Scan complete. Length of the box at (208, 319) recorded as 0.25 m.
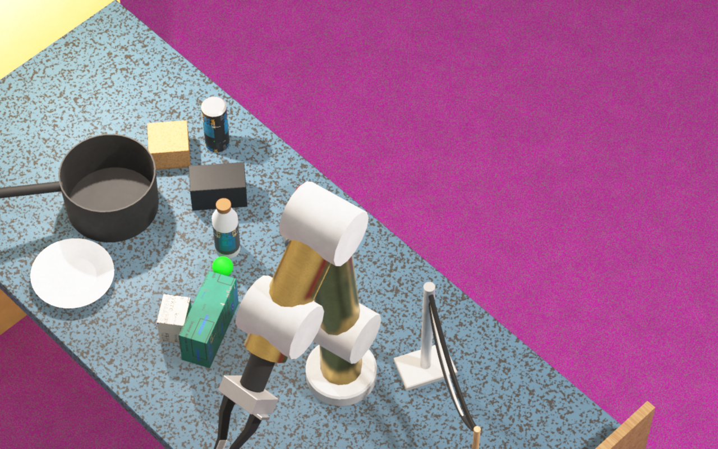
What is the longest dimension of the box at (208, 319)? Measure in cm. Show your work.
Physical span = 25.0 cm, as given
No estimate is needed, so the answer is 25.0 cm.
